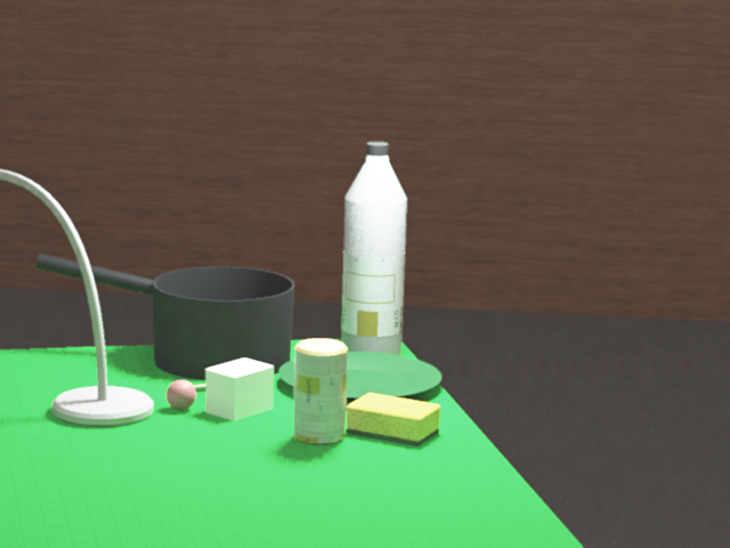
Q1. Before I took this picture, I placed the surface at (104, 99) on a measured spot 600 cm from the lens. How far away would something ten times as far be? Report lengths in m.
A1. 60 meters

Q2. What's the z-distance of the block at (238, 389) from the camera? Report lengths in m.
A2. ~2.64 meters

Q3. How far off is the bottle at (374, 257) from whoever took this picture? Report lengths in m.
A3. ~2.88 meters

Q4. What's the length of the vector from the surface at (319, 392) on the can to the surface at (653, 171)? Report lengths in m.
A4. ~3.54 meters

